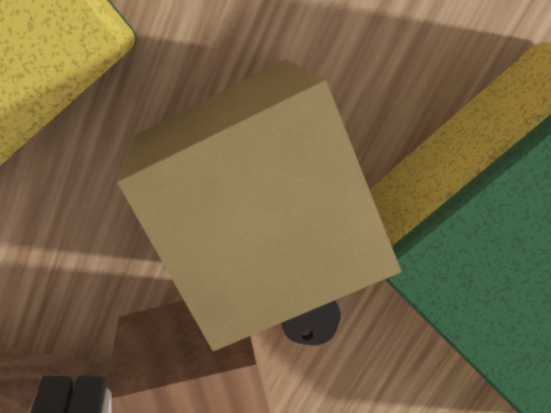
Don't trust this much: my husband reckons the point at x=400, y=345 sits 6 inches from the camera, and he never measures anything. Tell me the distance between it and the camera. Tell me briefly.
8 inches from the camera.
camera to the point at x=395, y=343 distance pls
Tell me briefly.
Roughly 8 inches.
